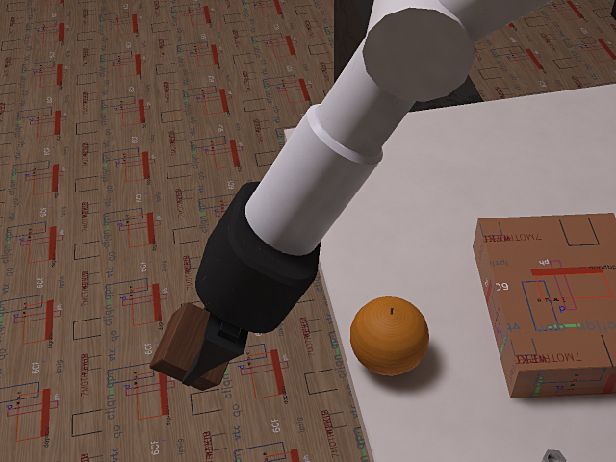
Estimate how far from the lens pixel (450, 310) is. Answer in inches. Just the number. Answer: 35.2
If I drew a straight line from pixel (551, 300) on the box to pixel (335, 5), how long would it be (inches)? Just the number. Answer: 62.1
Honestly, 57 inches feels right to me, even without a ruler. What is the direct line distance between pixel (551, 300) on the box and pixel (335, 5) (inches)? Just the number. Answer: 62.1
